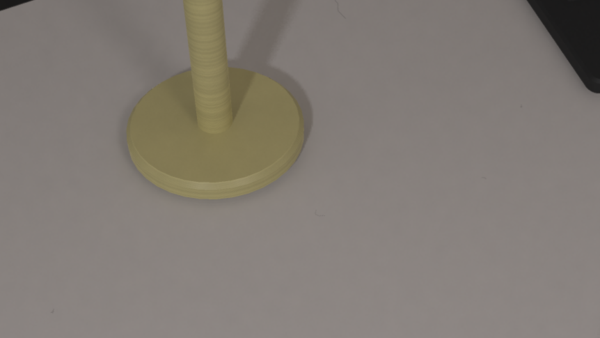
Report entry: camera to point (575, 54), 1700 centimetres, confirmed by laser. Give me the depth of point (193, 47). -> 57.1 centimetres
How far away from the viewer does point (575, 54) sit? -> About 66.7 centimetres, going by the photo. Is 1700 centimetres a typo?
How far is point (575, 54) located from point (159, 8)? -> 28.9 centimetres
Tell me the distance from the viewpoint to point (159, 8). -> 72.4 centimetres
